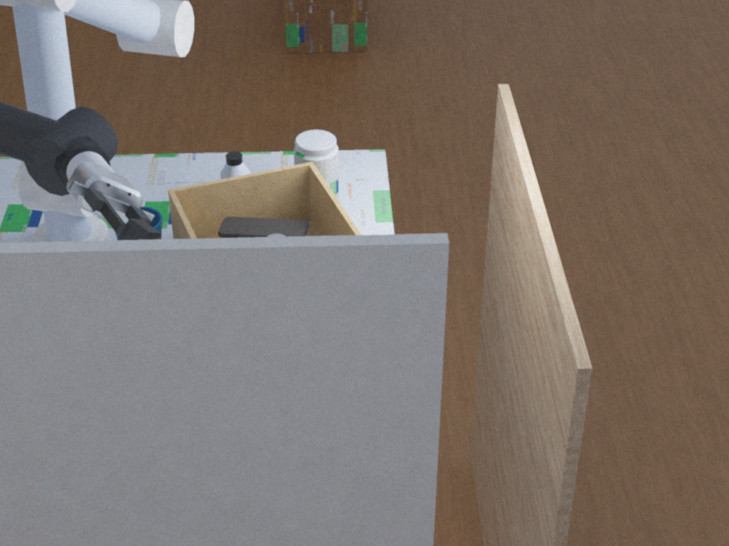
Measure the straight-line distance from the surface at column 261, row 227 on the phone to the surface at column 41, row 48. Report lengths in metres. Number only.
0.5
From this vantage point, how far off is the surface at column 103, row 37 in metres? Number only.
4.9
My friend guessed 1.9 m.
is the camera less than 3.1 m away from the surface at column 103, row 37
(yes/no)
No.
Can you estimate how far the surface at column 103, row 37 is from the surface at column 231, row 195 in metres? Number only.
3
